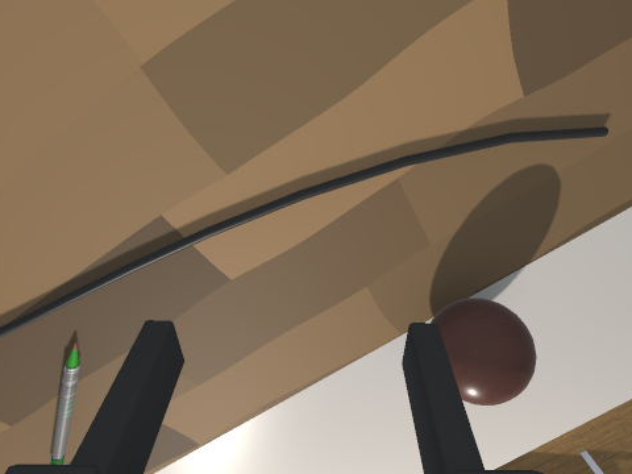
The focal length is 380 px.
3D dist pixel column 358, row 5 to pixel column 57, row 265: 18.9 cm
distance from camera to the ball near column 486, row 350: 21.8 cm
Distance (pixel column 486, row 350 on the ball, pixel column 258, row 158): 16.5 cm
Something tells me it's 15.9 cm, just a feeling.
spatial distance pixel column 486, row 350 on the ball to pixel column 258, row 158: 16.5 cm
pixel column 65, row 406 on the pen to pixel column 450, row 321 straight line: 24.6 cm
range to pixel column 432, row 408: 9.8 cm
